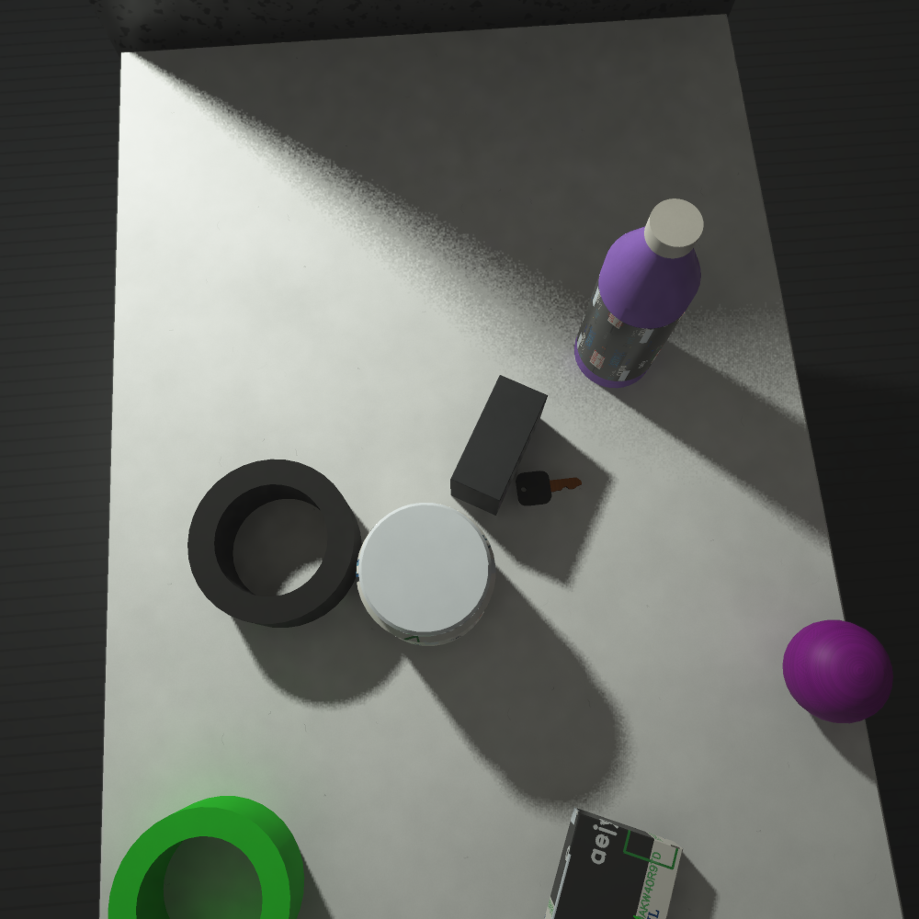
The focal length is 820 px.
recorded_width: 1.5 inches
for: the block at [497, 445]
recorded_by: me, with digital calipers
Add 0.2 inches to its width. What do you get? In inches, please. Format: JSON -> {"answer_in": 1.7}
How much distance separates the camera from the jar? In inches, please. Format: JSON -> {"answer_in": 19.8}
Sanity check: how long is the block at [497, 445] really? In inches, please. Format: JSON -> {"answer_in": 3.7}
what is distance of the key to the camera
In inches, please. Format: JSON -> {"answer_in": 24}
